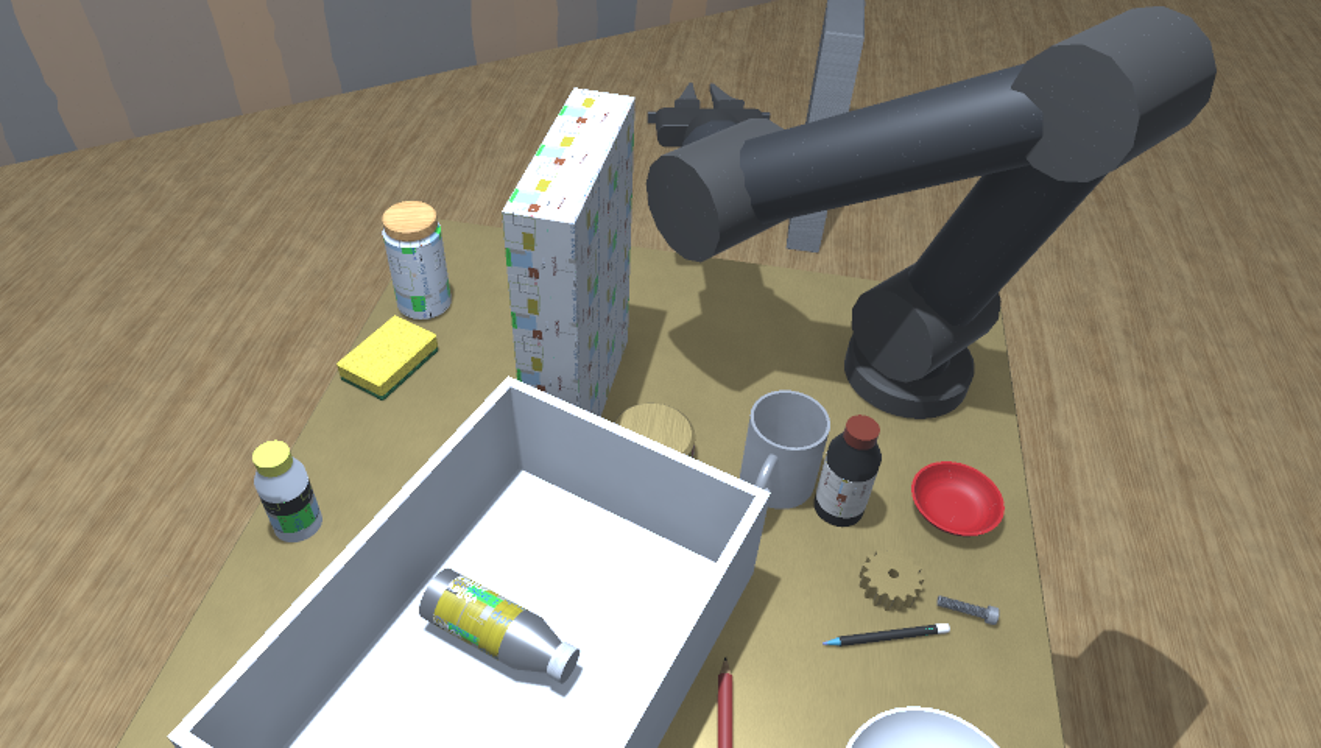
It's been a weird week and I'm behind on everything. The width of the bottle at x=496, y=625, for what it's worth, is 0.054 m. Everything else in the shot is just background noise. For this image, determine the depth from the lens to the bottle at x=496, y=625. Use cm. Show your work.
Actual span ≈ 5.4 cm (as stated)
Edges: (486, 654), (513, 603)
Span in the image = √((513 − 486)² + (654 − 603)²) = 58 px
Focal length ≈ 920 px
Depth = focal length × actual span ÷ span in the image = 920 × 5.4 ÷ 58 = 85.7 cm
